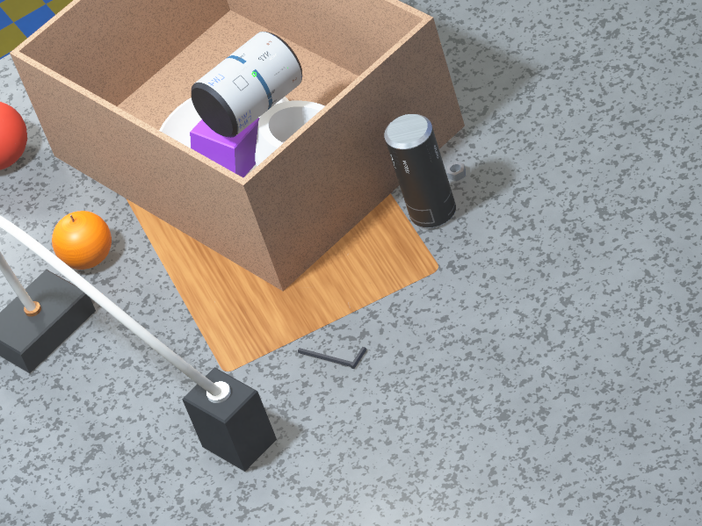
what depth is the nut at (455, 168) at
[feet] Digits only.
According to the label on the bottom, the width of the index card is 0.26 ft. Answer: 10.9
